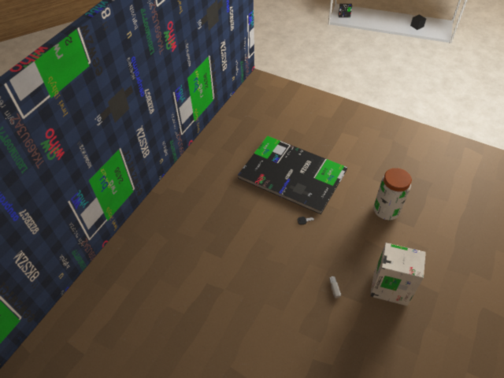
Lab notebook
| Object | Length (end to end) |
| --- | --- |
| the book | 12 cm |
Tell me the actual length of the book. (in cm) 12 cm.
